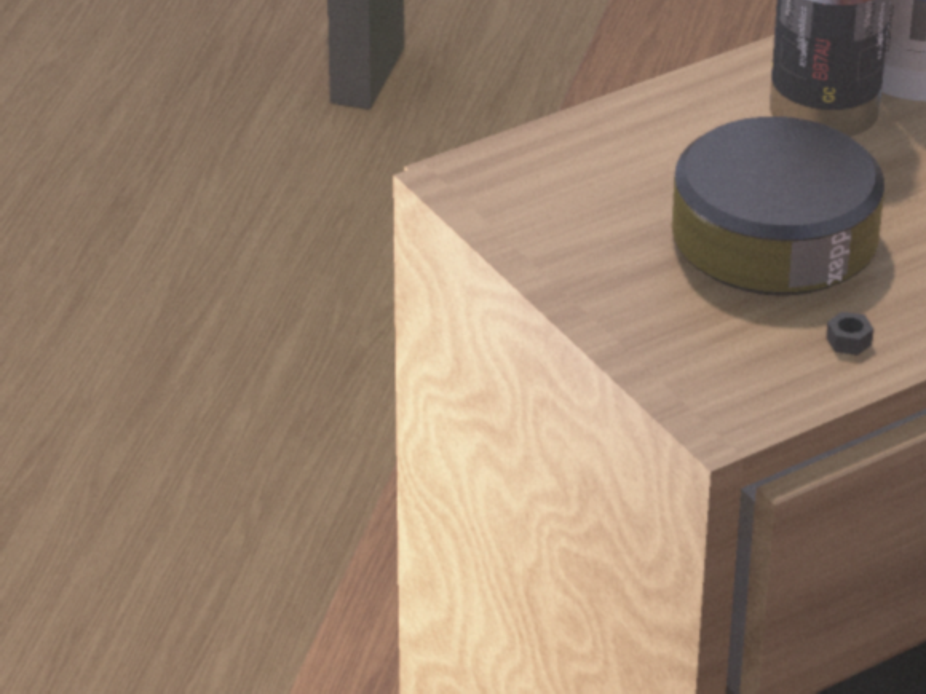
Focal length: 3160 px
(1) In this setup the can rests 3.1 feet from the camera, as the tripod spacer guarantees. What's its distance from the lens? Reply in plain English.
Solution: The distance from the camera to the can is 3.1 feet.
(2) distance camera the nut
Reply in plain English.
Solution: The z-distance from the camera to the nut is 3 feet.
